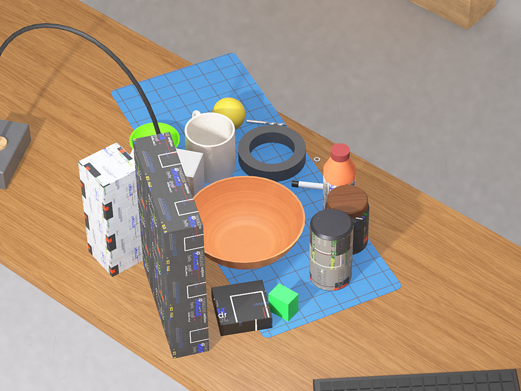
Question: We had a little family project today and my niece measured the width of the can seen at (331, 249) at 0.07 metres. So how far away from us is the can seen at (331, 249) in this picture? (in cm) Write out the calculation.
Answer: Real size ≈ 7.0 cm (from the question)
Opposite edges: (309, 249), (352, 250)
Apparent size = √((352 − 309)² + (250 − 249)²) = 43 px
Focal length ≈ 1770 px
Distance from the camera = focal length × real size / apparent size = 1770 × 7.0 / 43 = 288.1 cm
